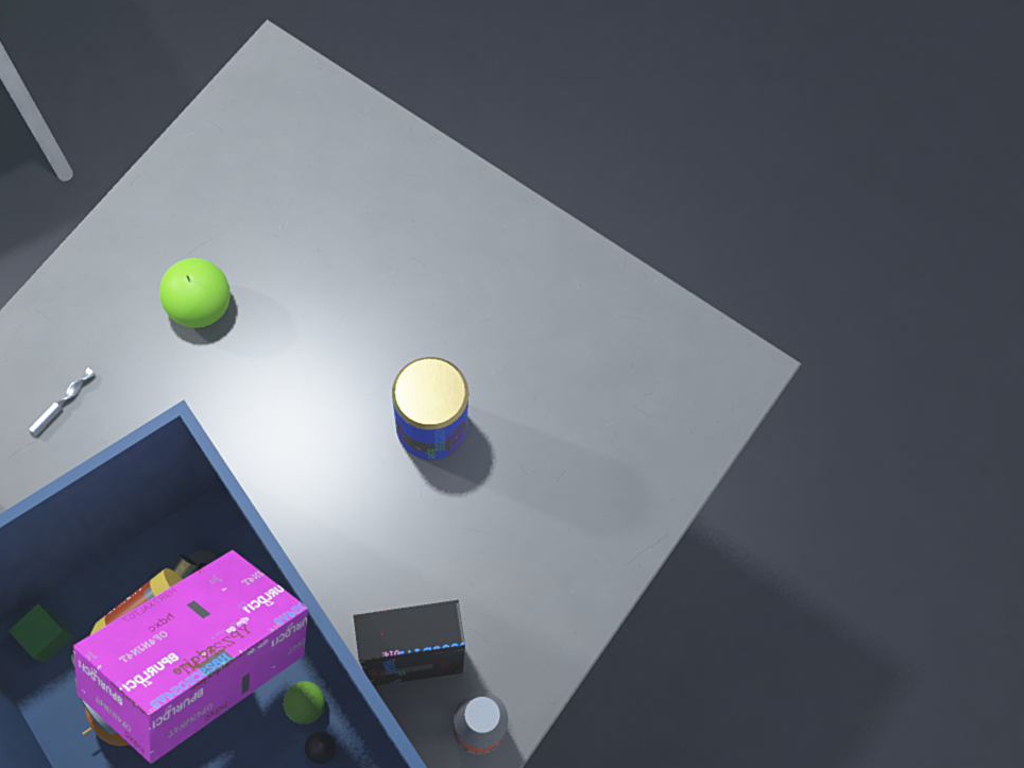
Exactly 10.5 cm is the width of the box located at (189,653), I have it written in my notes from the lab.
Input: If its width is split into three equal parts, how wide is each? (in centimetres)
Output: 3.5
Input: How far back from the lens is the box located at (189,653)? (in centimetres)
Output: 97.4
